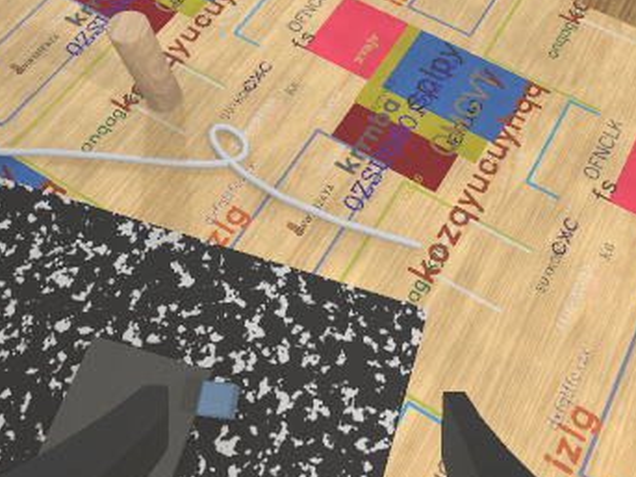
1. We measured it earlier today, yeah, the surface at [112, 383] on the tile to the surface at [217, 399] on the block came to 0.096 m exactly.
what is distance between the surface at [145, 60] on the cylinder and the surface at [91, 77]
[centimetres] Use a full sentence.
A string stretched from the surface at [145, 60] on the cylinder to the surface at [91, 77] would measure 12.7 centimeters.
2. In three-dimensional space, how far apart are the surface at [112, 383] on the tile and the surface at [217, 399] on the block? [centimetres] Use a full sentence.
Going straight from the surface at [112, 383] on the tile to the surface at [217, 399] on the block covers 9.6 centimeters.
